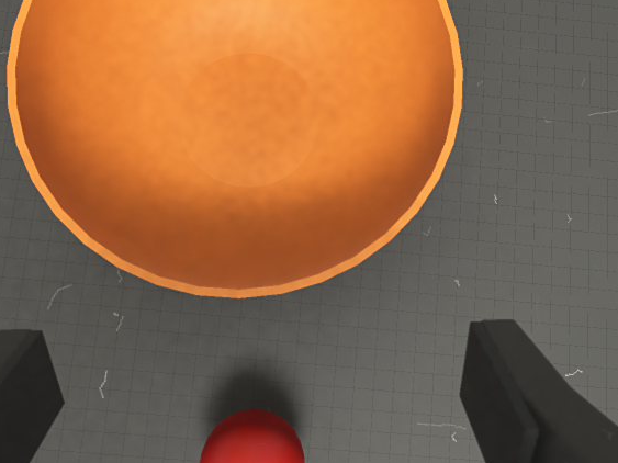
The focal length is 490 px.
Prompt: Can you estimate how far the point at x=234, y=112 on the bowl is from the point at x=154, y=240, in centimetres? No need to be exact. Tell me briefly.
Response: Roughly 8 centimeters.

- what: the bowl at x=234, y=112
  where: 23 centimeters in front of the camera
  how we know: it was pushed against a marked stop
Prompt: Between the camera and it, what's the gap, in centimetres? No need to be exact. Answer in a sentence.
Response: It's 23 centimeters away.

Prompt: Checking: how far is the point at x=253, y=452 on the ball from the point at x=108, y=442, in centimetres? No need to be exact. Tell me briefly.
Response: 8 centimeters

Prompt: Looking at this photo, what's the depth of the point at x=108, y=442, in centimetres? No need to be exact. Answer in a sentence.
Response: It's 21 centimeters away.

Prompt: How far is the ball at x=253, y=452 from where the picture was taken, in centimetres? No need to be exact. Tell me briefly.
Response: 18 centimeters from the camera.

